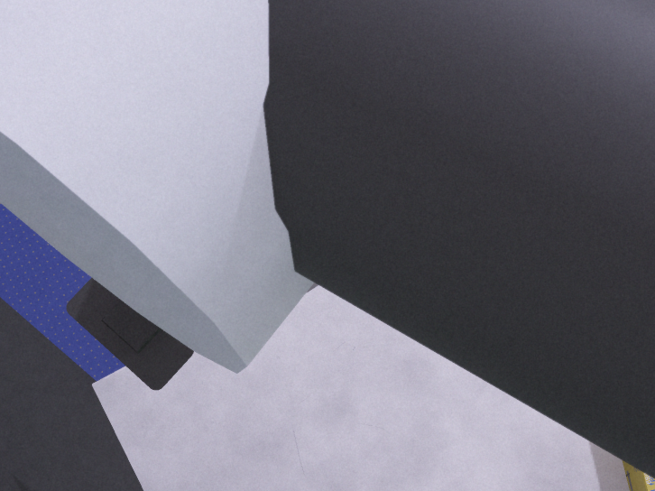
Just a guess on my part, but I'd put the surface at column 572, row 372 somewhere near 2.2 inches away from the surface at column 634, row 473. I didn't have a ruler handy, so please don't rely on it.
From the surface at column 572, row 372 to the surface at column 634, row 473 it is 22.1 inches.
